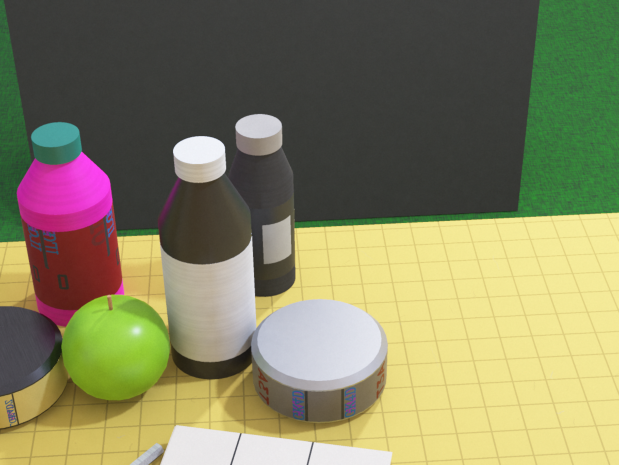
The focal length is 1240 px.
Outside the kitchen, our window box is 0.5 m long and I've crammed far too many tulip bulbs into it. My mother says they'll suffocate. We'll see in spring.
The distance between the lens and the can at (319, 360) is 0.751 m.
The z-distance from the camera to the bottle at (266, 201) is 0.811 m.
